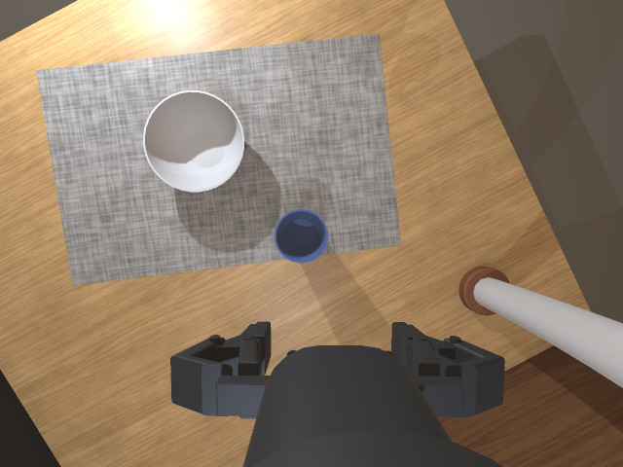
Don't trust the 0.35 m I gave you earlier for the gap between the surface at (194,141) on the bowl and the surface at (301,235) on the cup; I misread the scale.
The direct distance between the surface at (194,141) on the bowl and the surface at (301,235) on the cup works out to 0.26 m.
